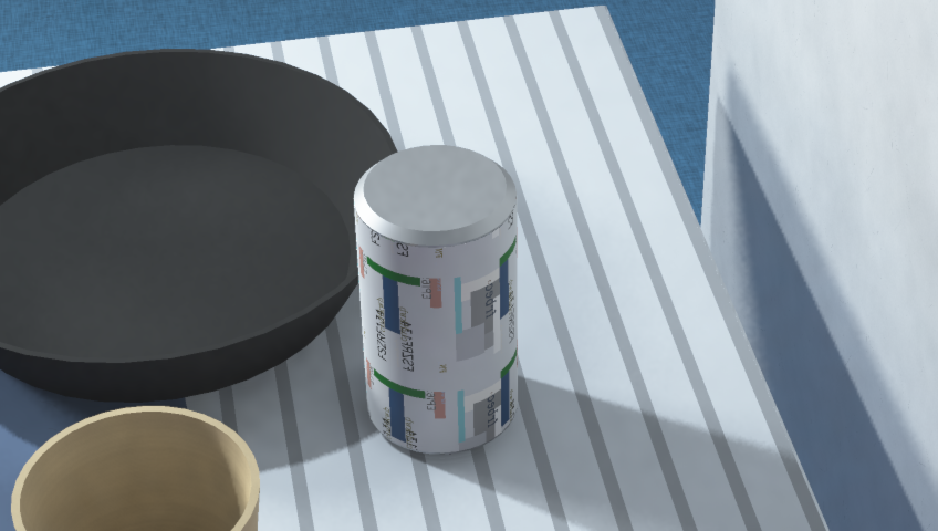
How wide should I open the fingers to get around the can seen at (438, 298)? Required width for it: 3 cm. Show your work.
Distance from the camera ≈ 88.3 cm
Edge pixels: (361, 301), (517, 298)
Size in the image = √((517 - 361)² + (301 - 298)²) = 156 px
Focal length ≈ 2140 px
Real size = distance from the camera × size in the image / focal length = 88.3 × 156 / 2140 = 6.4 cm
